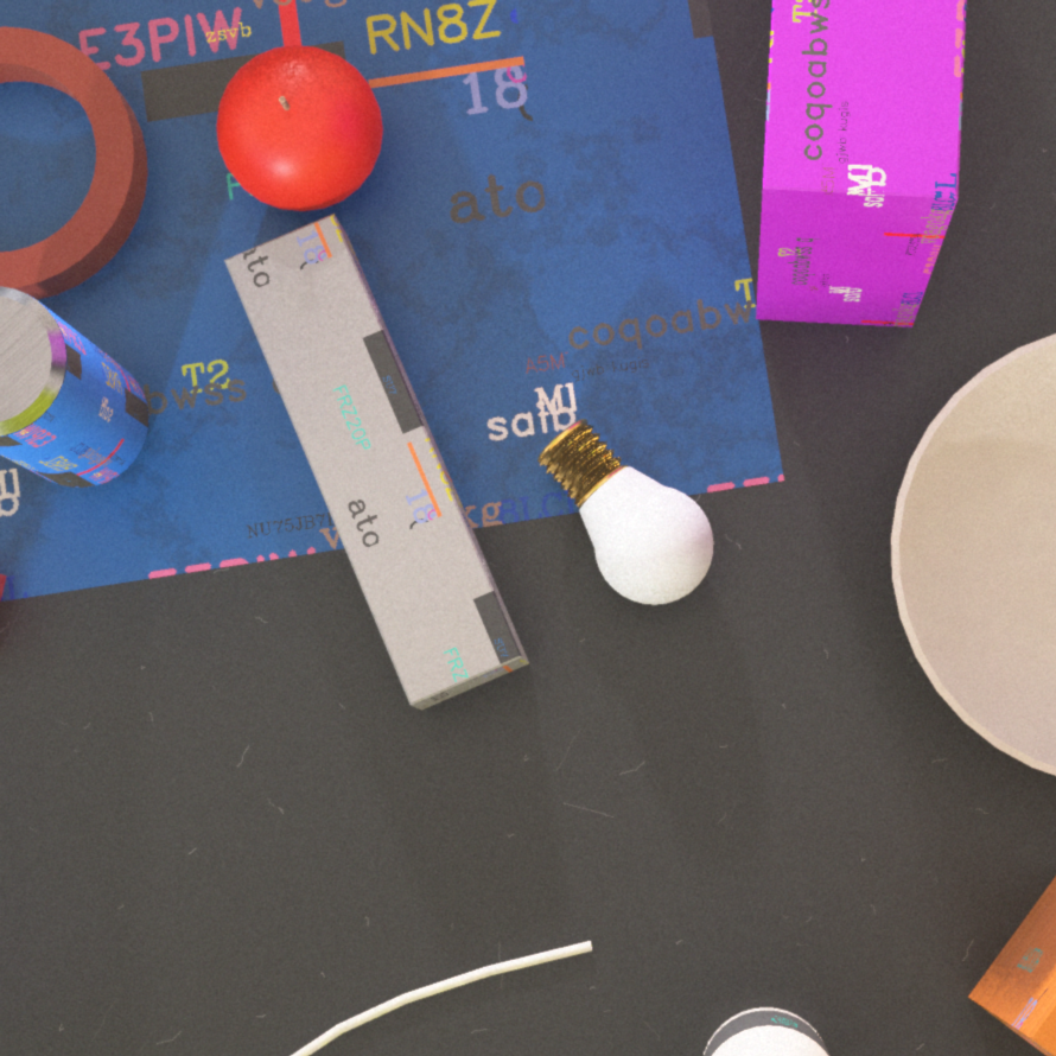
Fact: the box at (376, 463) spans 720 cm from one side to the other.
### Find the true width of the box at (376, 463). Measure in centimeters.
720 cm can't be right. It looks like about 4.7 cm.

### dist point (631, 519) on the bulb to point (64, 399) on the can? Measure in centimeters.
roughly 21.2 cm

